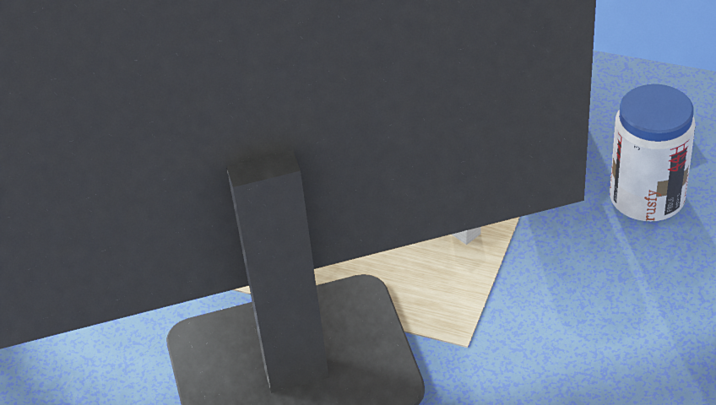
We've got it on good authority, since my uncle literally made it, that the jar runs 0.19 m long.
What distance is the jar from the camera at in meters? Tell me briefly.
1.9 m from the camera.
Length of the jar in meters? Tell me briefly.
0.19 m.
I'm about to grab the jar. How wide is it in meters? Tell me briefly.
0.1 m wide.
